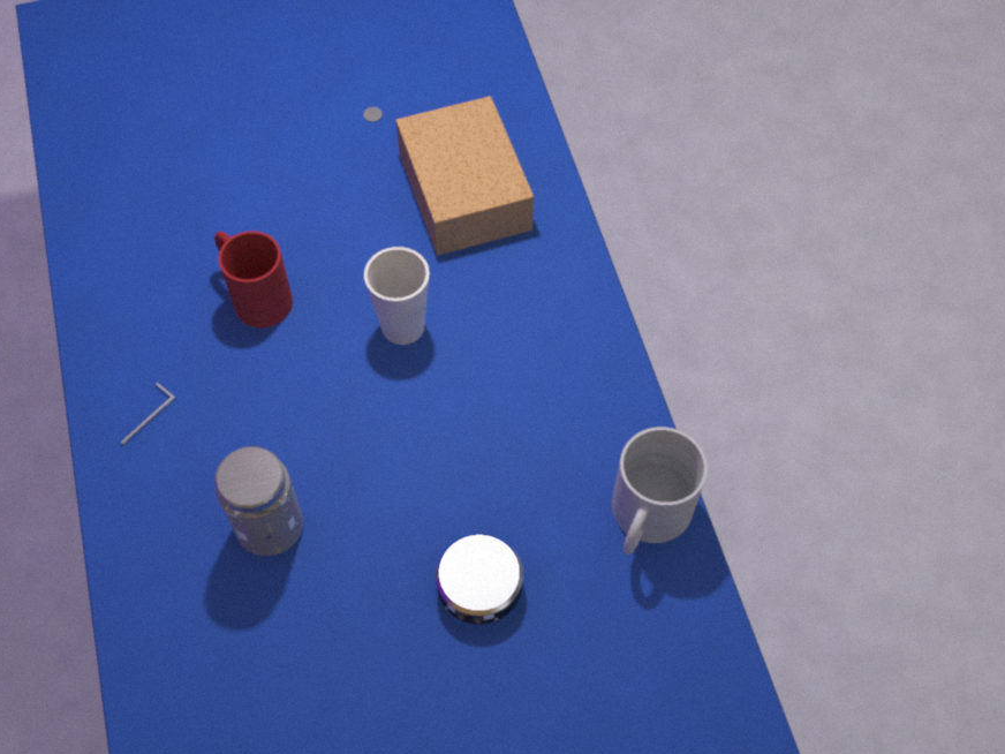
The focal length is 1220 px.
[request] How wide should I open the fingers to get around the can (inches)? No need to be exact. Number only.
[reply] 3
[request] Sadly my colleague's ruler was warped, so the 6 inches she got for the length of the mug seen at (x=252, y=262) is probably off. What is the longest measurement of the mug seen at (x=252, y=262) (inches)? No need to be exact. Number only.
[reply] 4
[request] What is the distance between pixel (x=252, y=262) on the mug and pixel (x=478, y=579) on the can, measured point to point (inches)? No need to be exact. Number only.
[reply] 18
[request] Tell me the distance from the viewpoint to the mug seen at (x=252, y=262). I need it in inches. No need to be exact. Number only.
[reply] 53
